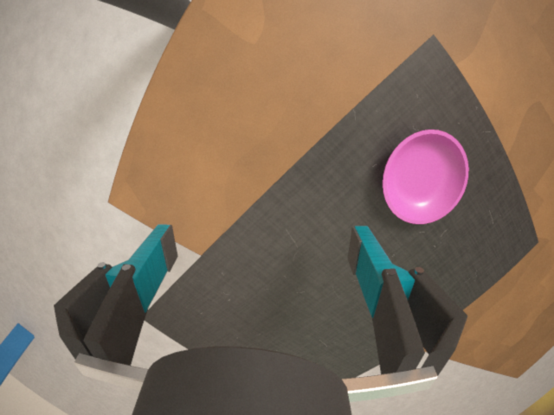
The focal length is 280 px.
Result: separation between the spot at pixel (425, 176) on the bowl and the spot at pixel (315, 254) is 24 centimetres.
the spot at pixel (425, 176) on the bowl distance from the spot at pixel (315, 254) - 24 centimetres.
